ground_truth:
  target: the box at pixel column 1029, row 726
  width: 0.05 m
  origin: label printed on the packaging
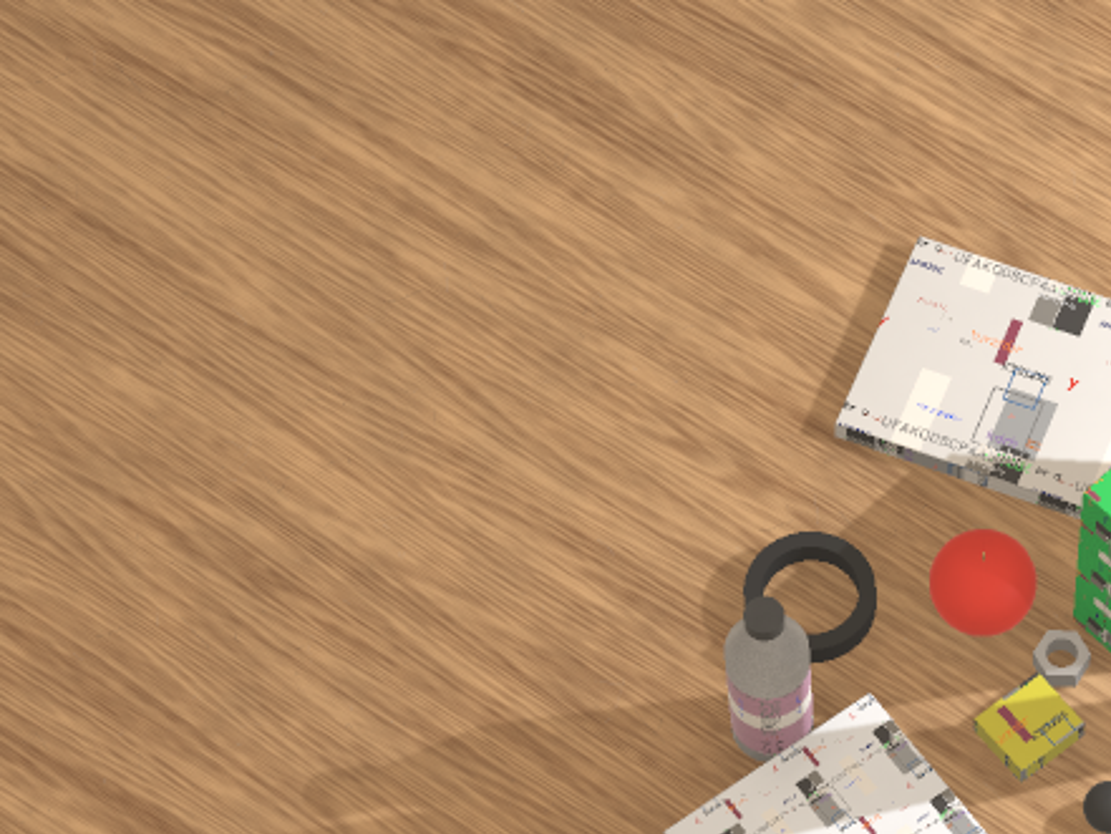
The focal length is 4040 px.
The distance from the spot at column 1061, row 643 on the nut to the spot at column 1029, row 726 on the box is 0.06 m.
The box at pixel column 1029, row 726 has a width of 0.05 m.
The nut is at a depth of 2.34 m.
